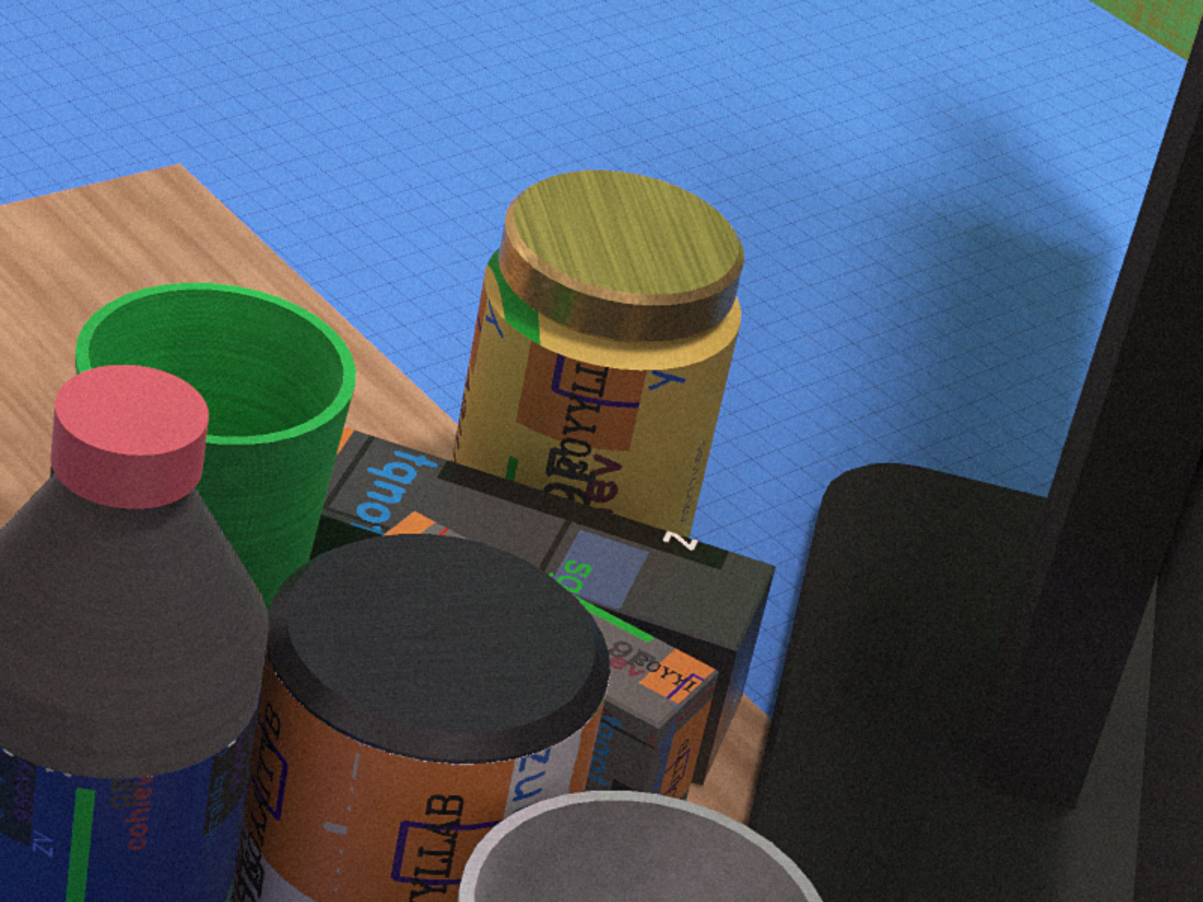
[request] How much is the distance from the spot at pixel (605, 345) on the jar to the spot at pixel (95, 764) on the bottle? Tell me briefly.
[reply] It's about 229mm.
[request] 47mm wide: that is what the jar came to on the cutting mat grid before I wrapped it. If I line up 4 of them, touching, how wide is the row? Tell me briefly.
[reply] That comes to 188mm.
